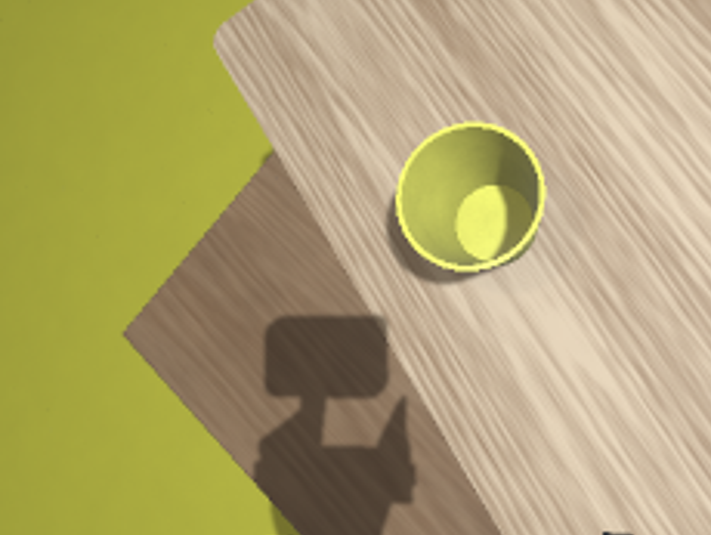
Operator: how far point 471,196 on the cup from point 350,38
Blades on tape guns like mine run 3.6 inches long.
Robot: I get 6.6 inches.
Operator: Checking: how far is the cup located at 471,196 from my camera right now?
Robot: 17.7 inches.
